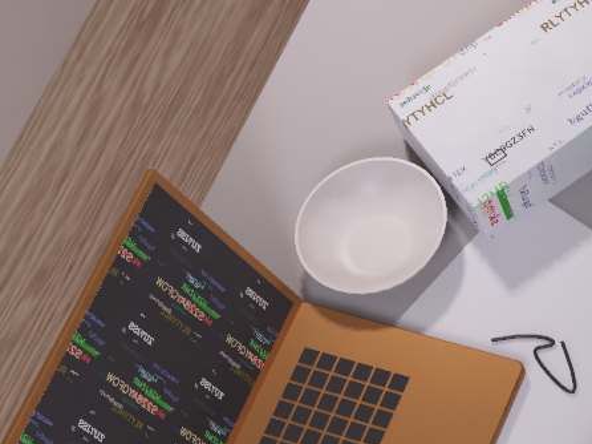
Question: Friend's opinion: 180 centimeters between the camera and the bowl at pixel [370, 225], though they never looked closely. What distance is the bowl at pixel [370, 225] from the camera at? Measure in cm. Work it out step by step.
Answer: Actual span ≈ 14.5 cm
Endpoints: (296, 225), (445, 225)
Span in the image = 445 - 296 = 149 px
Focal length ≈ 1820 px
Depth = focal length * actual span / span in the image = 1820 * 14.5 / 149 = 177.1 cm
